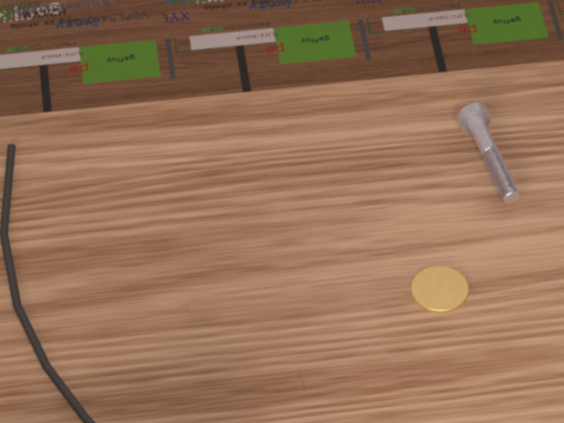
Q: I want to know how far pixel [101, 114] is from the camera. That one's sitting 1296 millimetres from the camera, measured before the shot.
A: 1296 millimetres
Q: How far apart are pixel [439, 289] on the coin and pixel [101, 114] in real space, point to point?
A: 223 millimetres
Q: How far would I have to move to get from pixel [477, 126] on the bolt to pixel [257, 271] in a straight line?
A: 150 millimetres
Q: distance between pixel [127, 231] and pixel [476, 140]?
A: 196 millimetres
